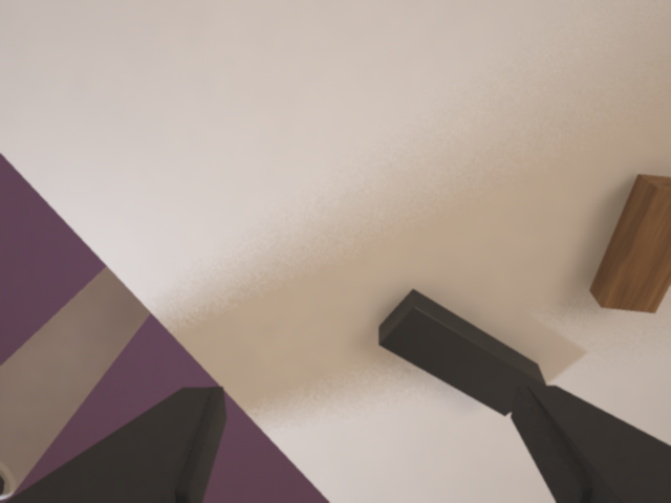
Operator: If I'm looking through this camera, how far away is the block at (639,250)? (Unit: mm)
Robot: 229 mm from the camera.
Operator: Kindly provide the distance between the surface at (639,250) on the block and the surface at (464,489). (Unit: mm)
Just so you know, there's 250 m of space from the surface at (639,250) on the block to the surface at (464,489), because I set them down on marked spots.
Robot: 250 m can't be right. It looks like about 247 mm.
